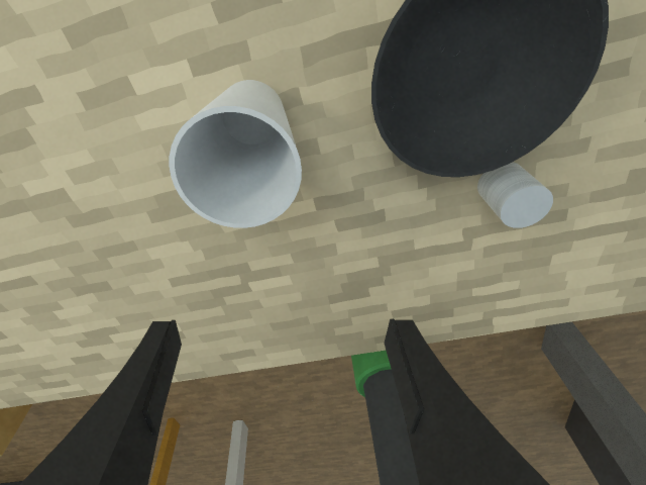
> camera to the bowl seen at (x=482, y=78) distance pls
The distance between the lens and the bowl seen at (x=482, y=78) is 28.1cm.
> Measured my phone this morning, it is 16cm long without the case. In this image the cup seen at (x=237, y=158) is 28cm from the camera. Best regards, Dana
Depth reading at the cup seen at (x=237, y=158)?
Along the camera's viewing axis, the cup seen at (x=237, y=158) is 28cm out.
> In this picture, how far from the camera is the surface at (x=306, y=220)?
The camera sees the surface at (x=306, y=220) at a depth of 35.5cm.
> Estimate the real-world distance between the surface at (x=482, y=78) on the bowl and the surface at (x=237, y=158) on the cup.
In the real scene, the surface at (x=482, y=78) on the bowl and the surface at (x=237, y=158) on the cup are separated by 19.3cm, point to point.
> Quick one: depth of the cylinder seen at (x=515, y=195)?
Measured from the camera, the cylinder seen at (x=515, y=195) is 30.3cm away.
